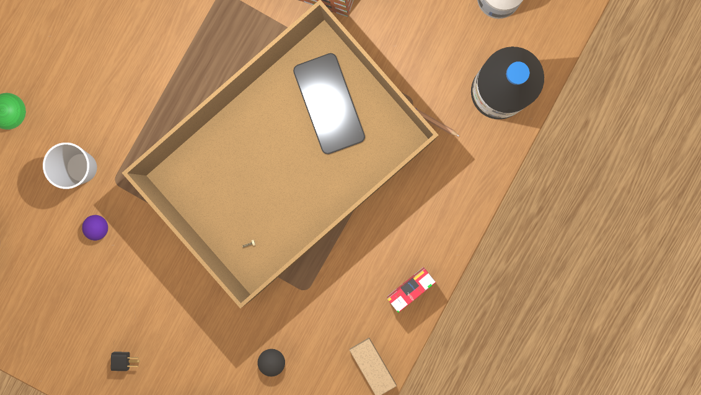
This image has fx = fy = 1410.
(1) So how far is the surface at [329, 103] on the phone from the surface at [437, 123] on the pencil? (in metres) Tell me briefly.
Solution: Around 0.17 m.
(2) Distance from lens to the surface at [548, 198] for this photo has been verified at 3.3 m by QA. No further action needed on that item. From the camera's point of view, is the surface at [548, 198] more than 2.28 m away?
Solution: Yes
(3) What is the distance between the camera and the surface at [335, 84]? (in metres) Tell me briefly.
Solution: 2.32 m from the camera.
